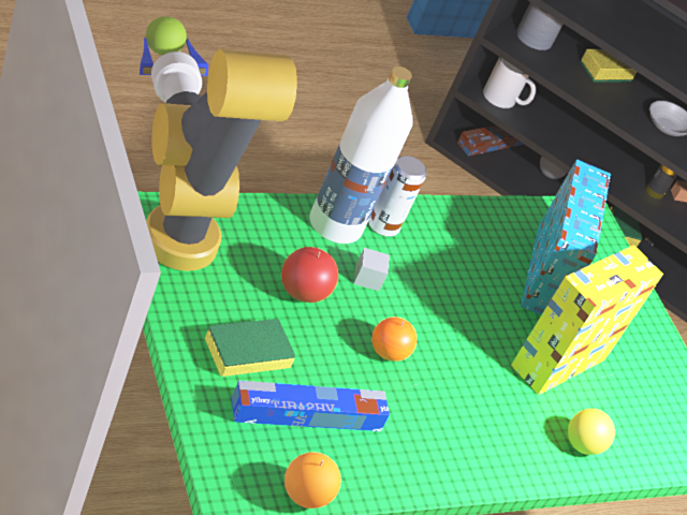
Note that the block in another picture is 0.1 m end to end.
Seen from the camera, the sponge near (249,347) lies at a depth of 2.03 m.
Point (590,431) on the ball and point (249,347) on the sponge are 0.5 m apart.
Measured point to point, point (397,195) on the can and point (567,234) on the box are 0.27 m apart.
